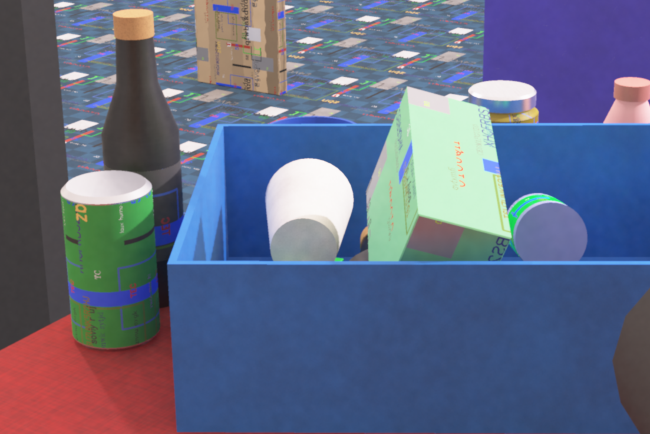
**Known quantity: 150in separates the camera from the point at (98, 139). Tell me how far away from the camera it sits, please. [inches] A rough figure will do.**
150in

